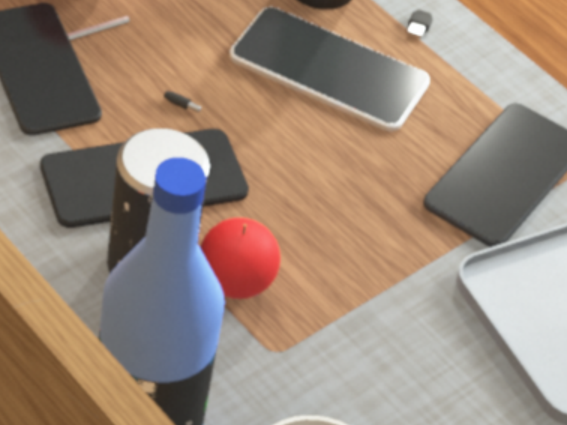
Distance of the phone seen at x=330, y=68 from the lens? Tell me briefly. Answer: It's 1.61 metres away.
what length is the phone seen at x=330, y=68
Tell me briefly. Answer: It measures roughly 0.16 metres.
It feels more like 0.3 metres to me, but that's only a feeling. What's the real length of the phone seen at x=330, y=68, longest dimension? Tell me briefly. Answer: 0.16 metres.
